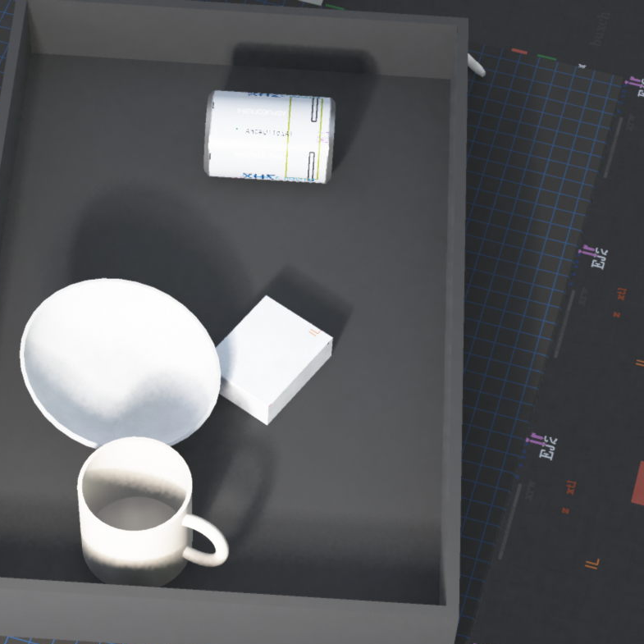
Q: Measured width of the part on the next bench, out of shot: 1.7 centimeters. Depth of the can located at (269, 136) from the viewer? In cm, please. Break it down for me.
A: Actual size ≈ 7.3 cm
Edge pixels: (266, 179), (272, 94)
Apparent size = √((272 − 266)² + (179 − 94)²) = 85 px
Focal length ≈ 2410 px
Distance from the camera = focal length × actual size ÷ apparent size = 2410 × 7.3 ÷ 85 = 207.0 cm
